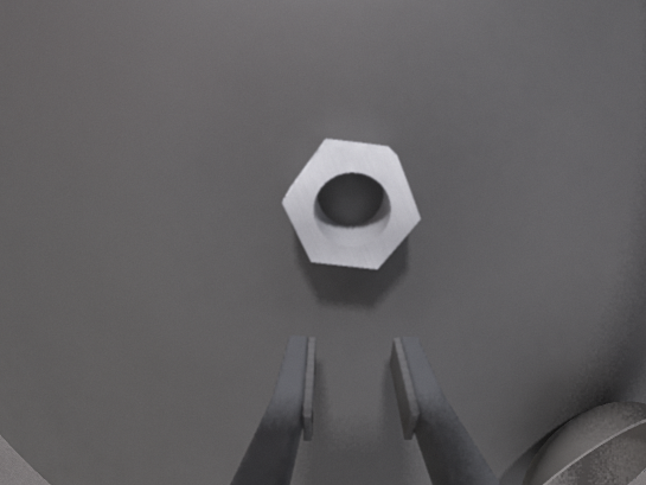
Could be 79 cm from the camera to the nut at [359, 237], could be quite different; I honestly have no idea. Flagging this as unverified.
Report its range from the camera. The depth is 10.4 cm.
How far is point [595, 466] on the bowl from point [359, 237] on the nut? Looks like 22.2 cm.
